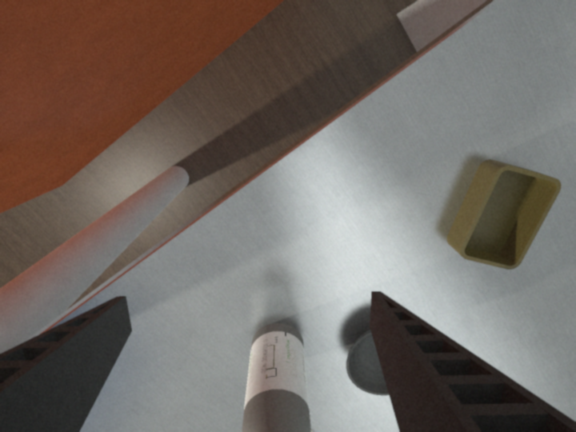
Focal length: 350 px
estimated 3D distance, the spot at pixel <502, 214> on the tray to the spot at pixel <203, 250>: 31 cm
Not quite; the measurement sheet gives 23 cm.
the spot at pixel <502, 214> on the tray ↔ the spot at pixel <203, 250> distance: 23 cm
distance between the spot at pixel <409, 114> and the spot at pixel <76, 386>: 24 cm
